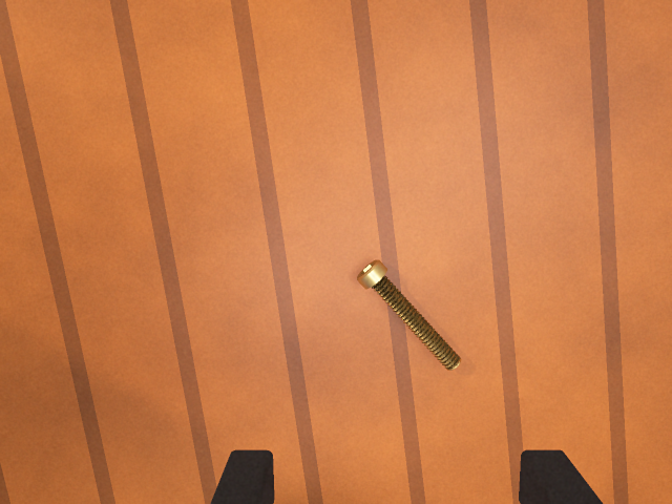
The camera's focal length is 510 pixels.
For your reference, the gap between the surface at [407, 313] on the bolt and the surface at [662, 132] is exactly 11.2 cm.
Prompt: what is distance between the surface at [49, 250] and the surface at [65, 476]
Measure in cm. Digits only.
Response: 8.9

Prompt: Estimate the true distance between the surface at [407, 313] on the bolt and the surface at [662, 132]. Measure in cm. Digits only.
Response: 11.2

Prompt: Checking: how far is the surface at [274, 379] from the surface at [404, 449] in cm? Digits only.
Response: 5.8

